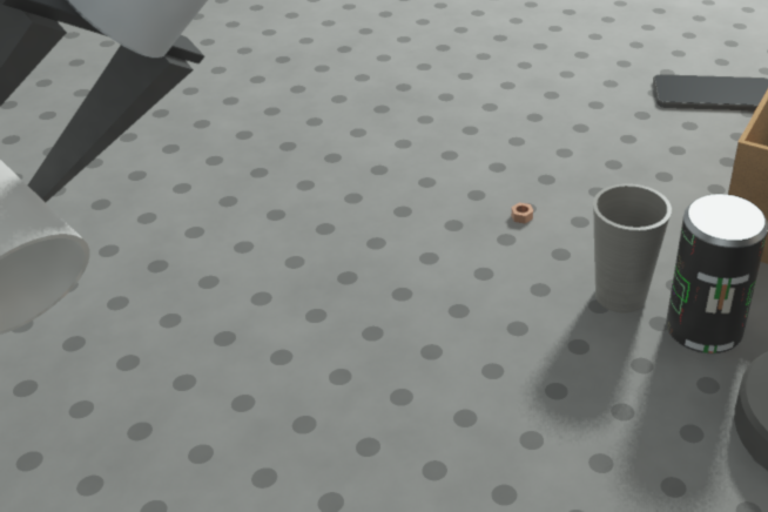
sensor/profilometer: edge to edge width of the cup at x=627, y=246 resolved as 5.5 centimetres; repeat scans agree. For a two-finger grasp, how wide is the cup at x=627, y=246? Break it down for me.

Physical span = 5.5 cm (your figure)
There's nothing to calculate: the width is 5.5 cm.
